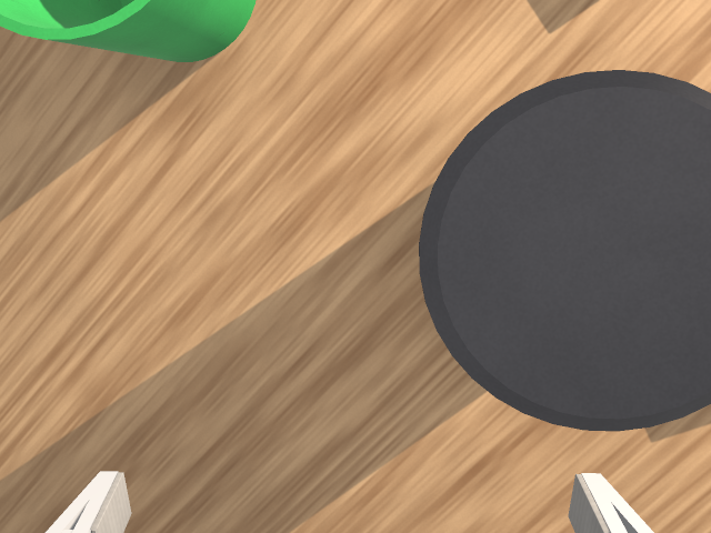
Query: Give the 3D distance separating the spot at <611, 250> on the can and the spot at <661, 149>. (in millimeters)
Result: Roughly 21 mm.
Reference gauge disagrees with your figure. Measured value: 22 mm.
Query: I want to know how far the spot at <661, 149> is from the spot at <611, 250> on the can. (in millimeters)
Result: 22 mm.
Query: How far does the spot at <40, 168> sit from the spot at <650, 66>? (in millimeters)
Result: Roughly 253 mm.
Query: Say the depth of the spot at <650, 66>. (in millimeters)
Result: Roughly 230 mm.
